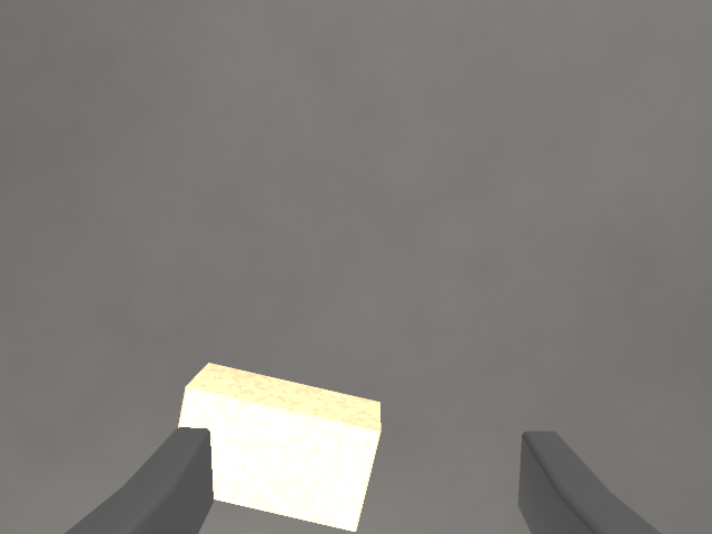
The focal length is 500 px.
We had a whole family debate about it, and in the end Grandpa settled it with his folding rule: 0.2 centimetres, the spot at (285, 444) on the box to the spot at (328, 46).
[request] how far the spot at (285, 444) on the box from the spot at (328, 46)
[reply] That 0.2 centimetres doesn't fit this picture. I'd estimate 13.5 centimetres.
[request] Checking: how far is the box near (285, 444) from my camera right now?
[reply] 16.7 centimetres
